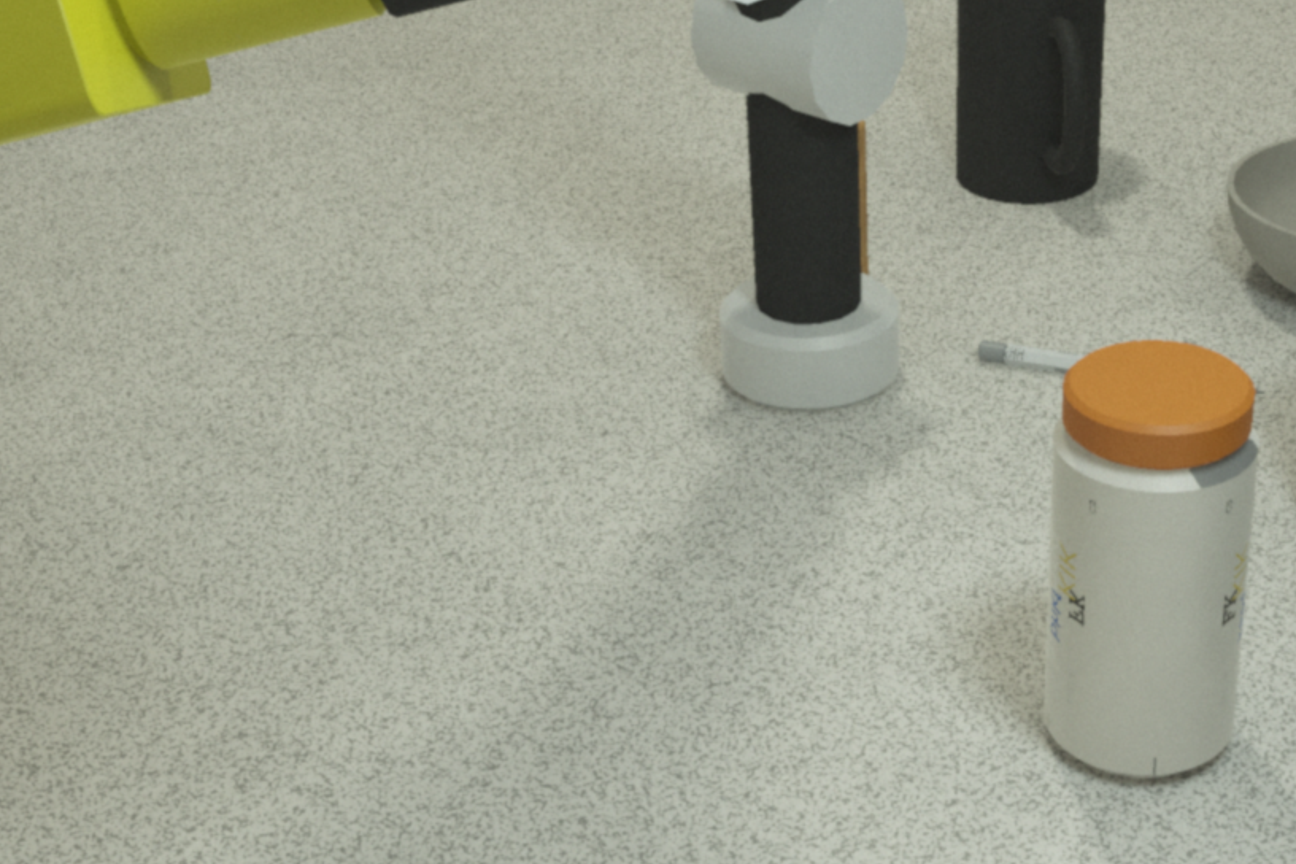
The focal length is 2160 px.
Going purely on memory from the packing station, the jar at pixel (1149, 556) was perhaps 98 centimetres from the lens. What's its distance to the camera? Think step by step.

Actual size ≈ 13.9 cm
Endpoints: (1133, 775), (1162, 339)
Size in the image = √((1162 - 1133)² + (775 - 339)²) = 437 px
Distance = focal length · actual size / size in the image = 2160 · 13.9 / 437 = 68.7 cm
